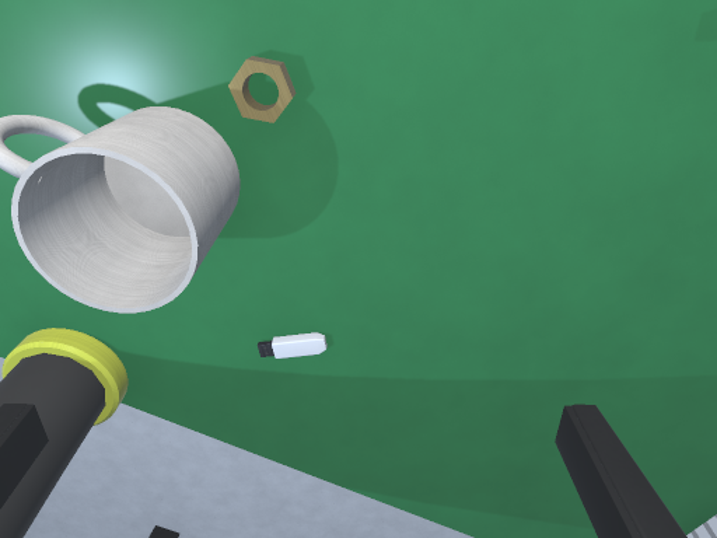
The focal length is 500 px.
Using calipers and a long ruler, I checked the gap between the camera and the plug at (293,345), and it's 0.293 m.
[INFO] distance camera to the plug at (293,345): 0.293 m
